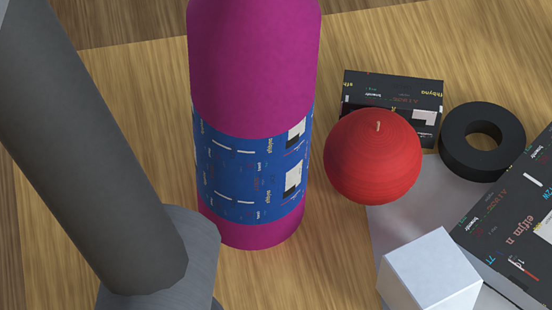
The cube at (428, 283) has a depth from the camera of 0.81 m.
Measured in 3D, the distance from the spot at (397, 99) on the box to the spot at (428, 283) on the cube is 0.172 m.
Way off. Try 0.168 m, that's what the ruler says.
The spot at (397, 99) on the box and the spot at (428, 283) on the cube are 0.168 m apart.
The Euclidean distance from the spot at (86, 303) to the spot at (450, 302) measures 0.271 m.
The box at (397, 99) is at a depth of 0.888 m.
